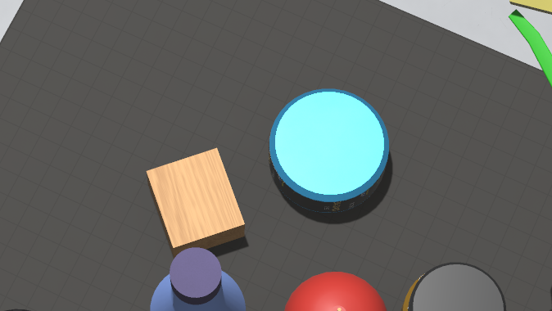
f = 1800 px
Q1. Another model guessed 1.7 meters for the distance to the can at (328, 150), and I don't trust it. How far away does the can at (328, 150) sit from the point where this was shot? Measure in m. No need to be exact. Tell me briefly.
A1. I'd say 1.3 meters.

